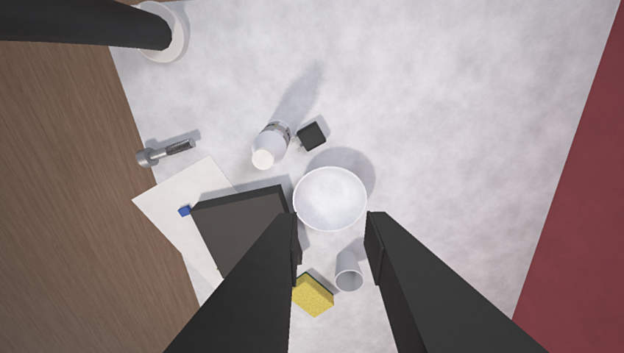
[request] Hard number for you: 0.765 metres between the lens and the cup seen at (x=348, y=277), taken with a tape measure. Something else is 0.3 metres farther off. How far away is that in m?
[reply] 1.065 metres
